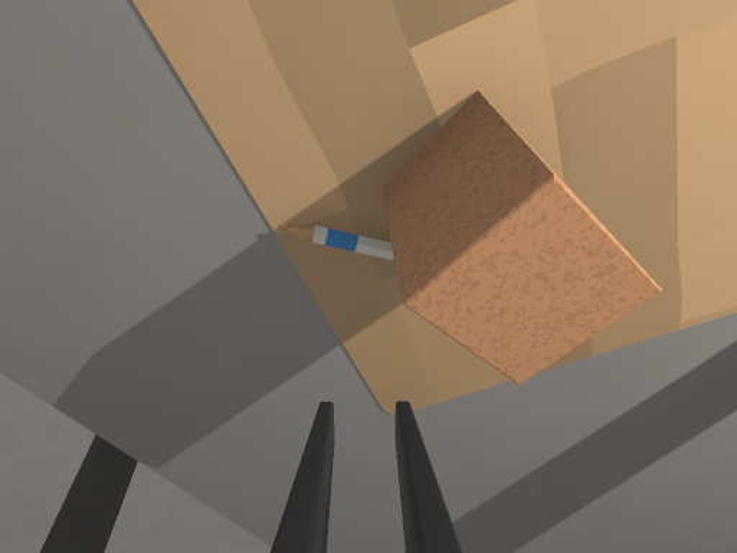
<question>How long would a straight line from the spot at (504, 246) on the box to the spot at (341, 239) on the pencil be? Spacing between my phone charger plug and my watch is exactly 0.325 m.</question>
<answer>Around 0.109 m, point to point.</answer>
